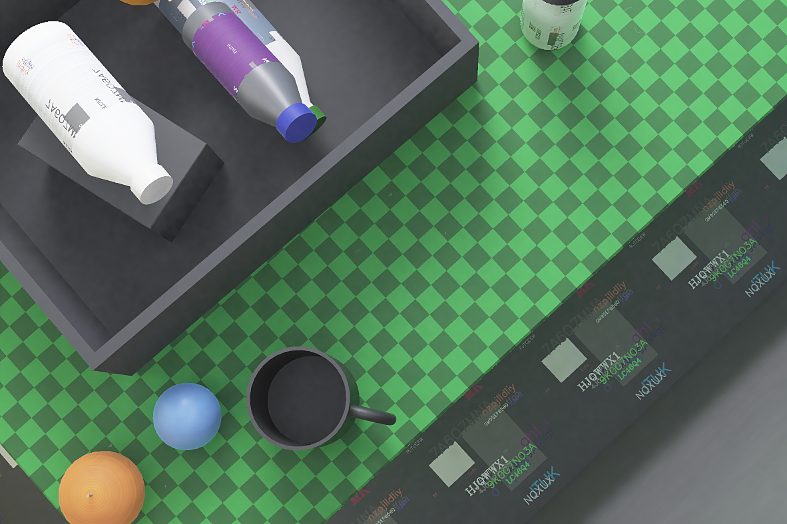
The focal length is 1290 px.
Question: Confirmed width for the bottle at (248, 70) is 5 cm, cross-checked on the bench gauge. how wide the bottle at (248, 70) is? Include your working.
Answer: Actual span ≈ 5.0 cm, as given
No estimate is needed, so the answer is 5.0 cm.
